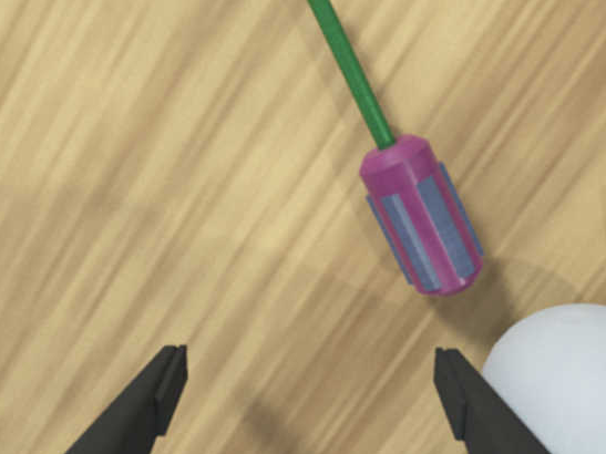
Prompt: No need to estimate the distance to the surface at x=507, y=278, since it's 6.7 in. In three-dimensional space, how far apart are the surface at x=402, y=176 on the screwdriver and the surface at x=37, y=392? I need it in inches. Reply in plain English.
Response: It comes to 5 in.

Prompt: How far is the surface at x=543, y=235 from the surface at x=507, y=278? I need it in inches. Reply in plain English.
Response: 0.6 in

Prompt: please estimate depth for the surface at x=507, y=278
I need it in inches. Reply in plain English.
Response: That's 6.7 in.

